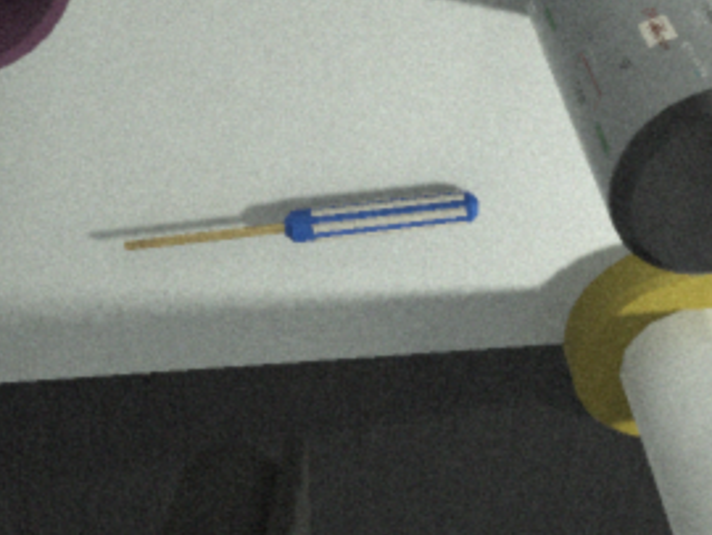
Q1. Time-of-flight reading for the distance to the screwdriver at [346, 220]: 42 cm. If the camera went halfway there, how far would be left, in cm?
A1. 21

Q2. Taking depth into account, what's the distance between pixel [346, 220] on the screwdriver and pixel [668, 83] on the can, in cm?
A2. 18

